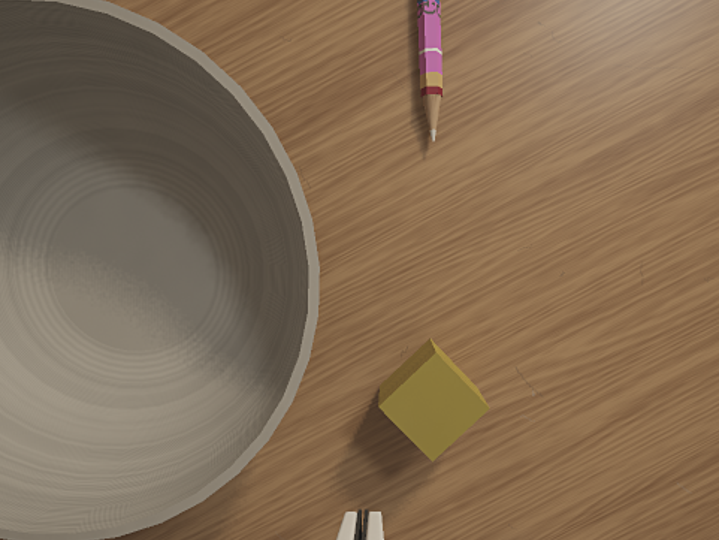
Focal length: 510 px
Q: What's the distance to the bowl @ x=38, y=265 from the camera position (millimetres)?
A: The bowl @ x=38, y=265 sits about 201 millimeters away.
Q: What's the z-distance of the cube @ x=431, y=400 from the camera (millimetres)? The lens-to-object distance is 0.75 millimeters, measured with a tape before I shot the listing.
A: I think there's been a mix-up: it looks like 171 millimeters, not 0.75 millimeters.
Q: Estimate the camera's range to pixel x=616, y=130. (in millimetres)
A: Looks like 190 millimeters.
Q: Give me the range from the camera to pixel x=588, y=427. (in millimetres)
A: Around 195 millimeters.
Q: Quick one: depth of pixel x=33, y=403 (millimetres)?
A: Somewhere near 191 millimeters.
